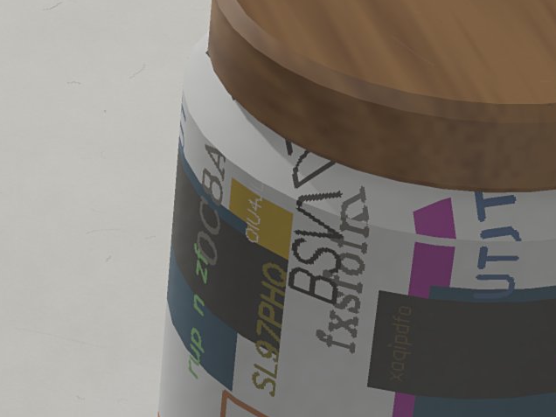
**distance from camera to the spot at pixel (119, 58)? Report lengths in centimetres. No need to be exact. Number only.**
62

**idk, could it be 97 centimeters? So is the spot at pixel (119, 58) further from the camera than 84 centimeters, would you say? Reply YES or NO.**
NO.

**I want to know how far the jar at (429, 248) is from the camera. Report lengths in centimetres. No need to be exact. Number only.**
41

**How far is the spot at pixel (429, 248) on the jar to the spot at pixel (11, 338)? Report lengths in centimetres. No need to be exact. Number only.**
14

